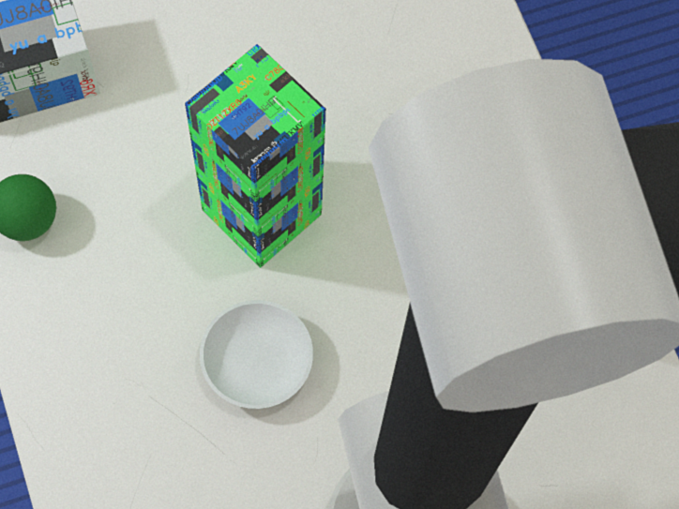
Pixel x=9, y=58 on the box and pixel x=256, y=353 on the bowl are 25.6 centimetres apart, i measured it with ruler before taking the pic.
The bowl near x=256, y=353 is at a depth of 91.6 centimetres.
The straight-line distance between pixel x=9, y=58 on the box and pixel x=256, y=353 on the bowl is 25.6 centimetres.
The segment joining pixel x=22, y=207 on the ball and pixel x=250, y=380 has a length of 18.8 centimetres.
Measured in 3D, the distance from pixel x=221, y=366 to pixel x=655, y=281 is 55.3 centimetres.
